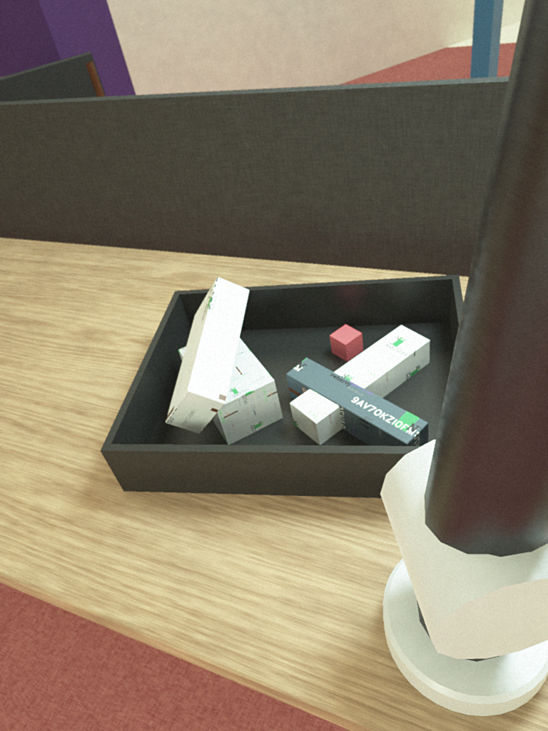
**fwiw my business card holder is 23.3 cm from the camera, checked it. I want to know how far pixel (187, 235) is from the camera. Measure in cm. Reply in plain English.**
About 114.9 cm from the camera.

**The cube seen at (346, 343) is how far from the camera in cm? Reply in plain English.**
Roughly 74.5 cm.

